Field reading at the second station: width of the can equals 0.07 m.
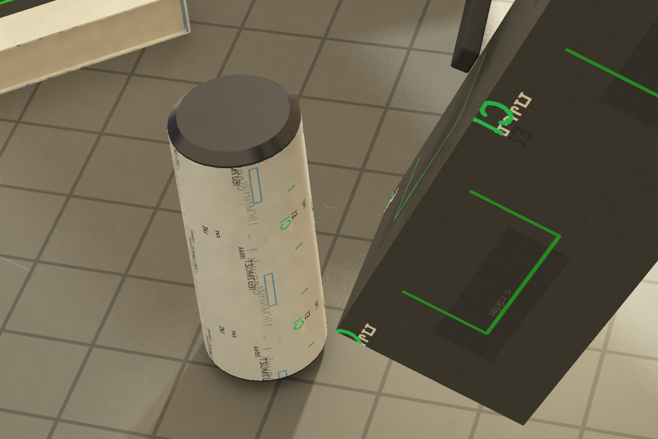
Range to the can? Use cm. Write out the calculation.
Real size ≈ 7.0 cm (from the question)
Edges: (186, 238), (313, 217)
Size in pixels = √((313 − 186)² + (238 − 217)²) = 129 px
Focal length ≈ 2370 px
Depth = focal length × real size ÷ size in pixels = 2370 × 7.0 ÷ 129 = 128.6 cm
